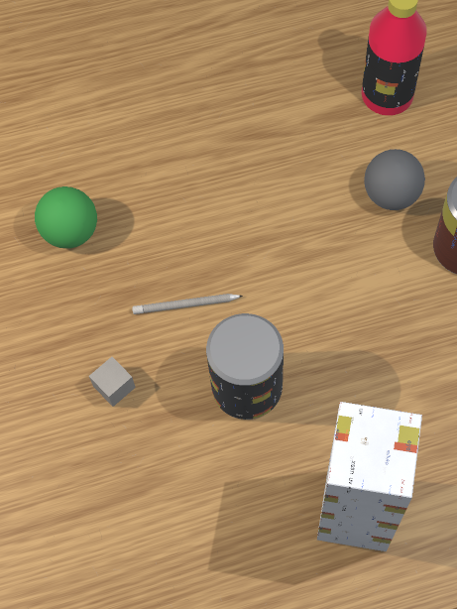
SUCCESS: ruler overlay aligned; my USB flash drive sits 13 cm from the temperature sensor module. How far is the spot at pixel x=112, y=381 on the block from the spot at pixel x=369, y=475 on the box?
~33.6 cm

